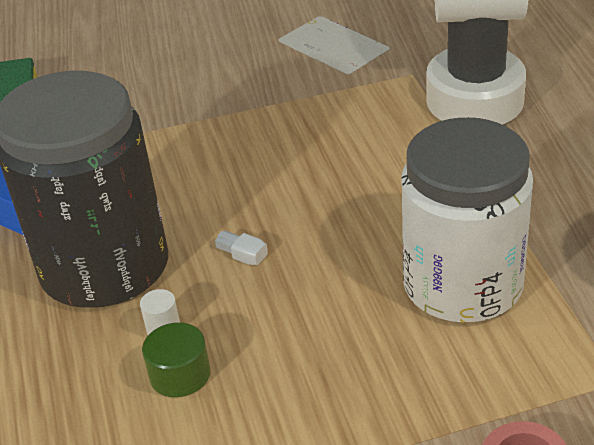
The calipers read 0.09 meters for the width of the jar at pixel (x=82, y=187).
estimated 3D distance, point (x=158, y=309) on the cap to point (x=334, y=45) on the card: 0.386 meters
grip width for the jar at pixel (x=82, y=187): 0.09 meters
